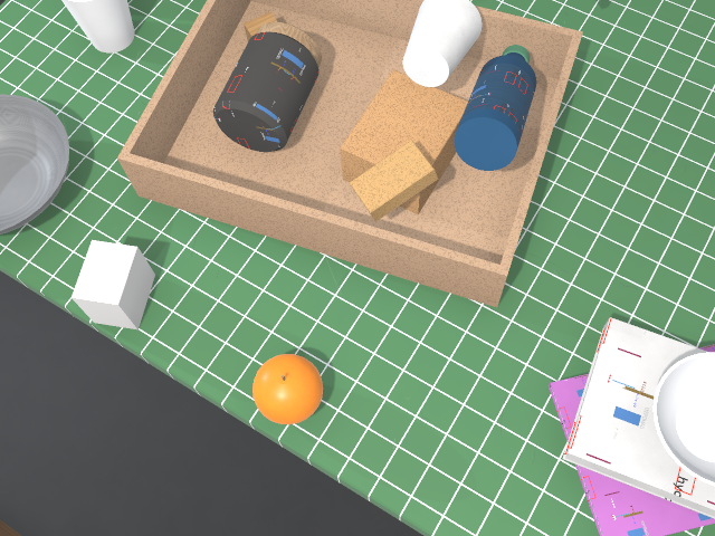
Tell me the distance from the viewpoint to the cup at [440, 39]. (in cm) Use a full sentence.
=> The cup at [440, 39] has a depth from the camera of 80.4 centimetres.
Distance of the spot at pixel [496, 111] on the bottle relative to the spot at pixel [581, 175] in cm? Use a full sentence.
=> The vector from the spot at pixel [496, 111] on the bottle to the spot at pixel [581, 175] has a length of 16.9 centimetres.
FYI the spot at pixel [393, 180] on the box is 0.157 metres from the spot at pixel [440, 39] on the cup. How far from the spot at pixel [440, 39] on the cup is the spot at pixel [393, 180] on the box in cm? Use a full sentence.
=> Taking depth into account, the spot at pixel [393, 180] on the box and the spot at pixel [440, 39] on the cup are 15.7 centimetres apart.
